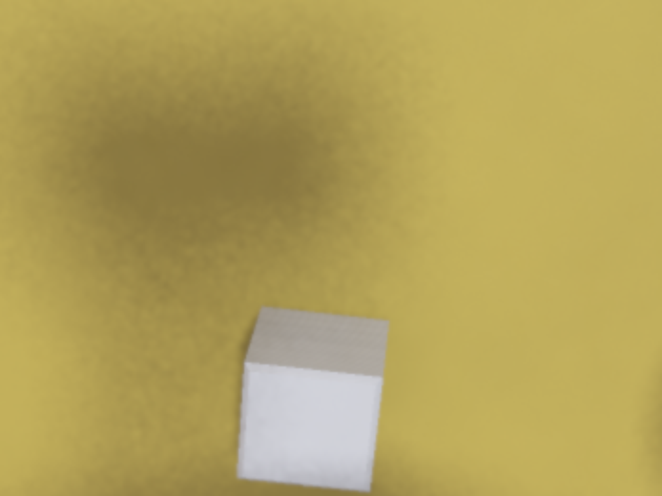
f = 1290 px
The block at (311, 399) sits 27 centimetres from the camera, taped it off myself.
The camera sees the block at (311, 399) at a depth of 27 centimetres.
